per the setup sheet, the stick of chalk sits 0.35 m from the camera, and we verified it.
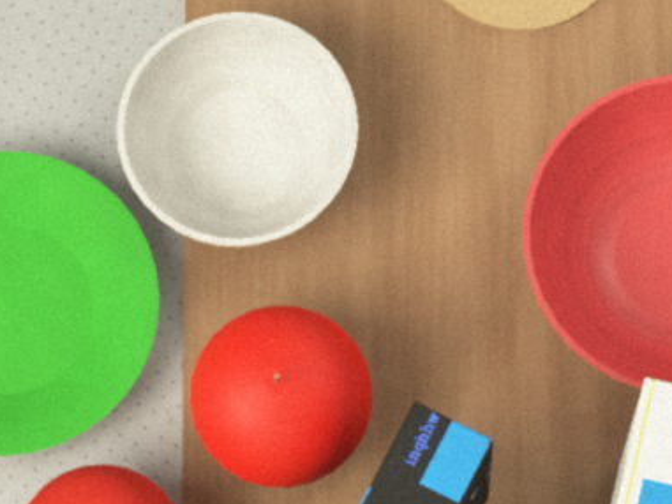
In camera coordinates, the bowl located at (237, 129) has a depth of 1.7 m.
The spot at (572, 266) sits 1.7 m from the camera.
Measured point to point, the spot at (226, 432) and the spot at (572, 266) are 0.2 m apart.
